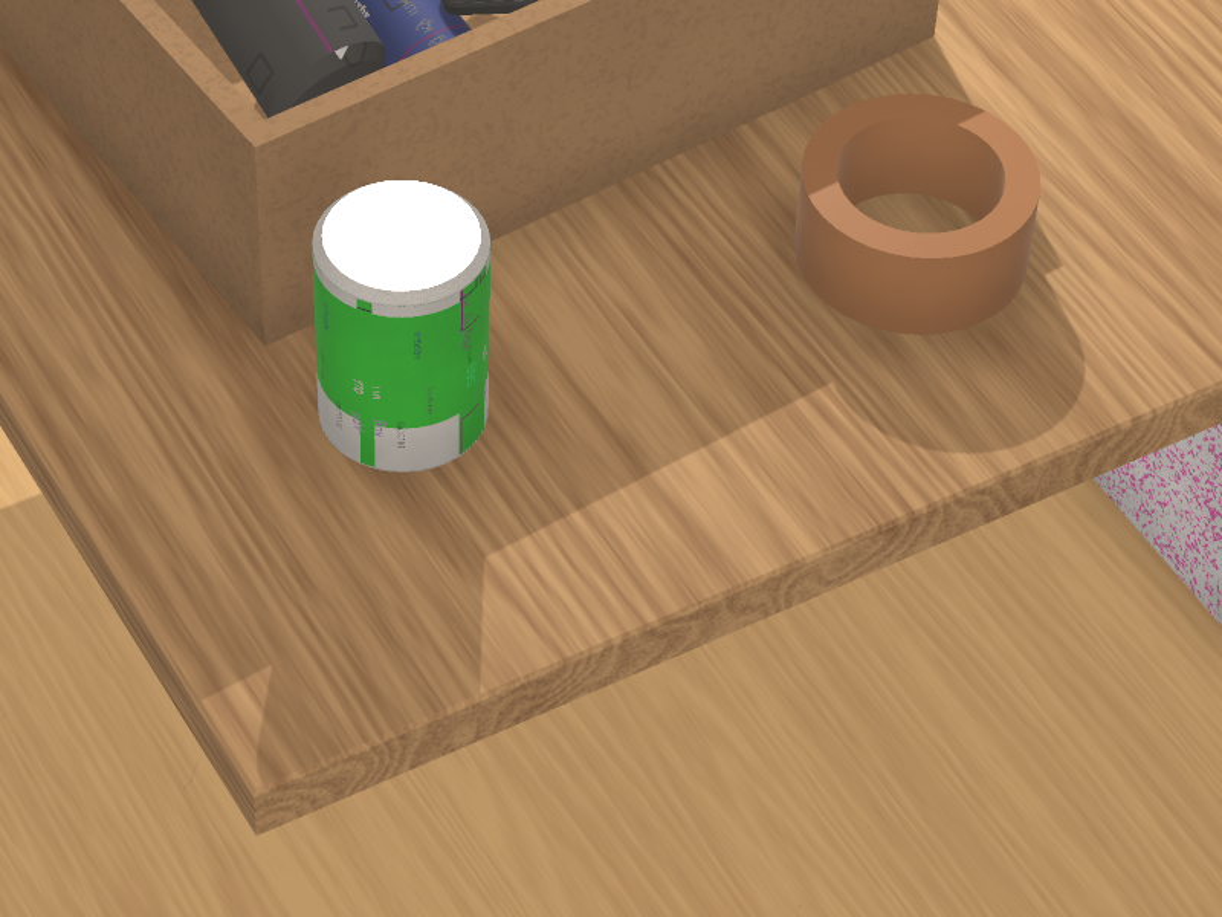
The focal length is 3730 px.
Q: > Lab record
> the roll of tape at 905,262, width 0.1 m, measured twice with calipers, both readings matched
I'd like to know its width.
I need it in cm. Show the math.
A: Actual span ≈ 10.0 cm (your figure)
No estimate is needed, so the answer is 10.0 cm.
